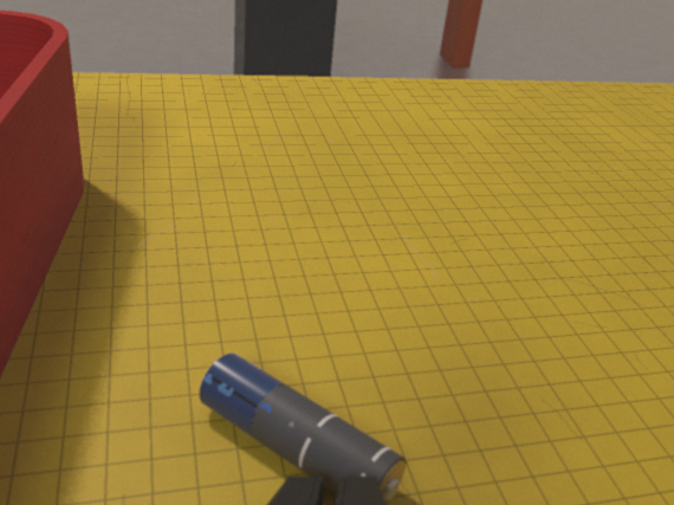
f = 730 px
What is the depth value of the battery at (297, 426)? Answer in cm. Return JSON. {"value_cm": 16}
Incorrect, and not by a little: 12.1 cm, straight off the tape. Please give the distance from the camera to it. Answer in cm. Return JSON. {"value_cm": 12.1}
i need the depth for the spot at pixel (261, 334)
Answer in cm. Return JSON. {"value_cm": 15.5}
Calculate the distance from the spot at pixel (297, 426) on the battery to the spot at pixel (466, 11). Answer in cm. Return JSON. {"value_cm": 191.2}
